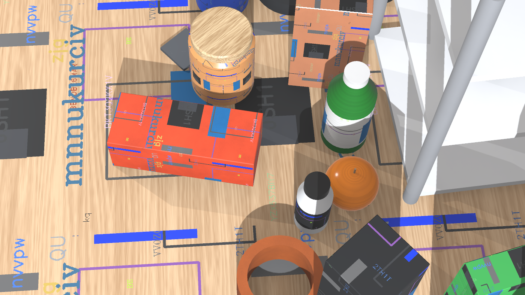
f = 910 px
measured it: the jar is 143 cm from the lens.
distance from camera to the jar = 143 cm.
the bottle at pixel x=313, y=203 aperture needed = 5 cm.
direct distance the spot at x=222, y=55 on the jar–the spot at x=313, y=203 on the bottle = 28 cm.
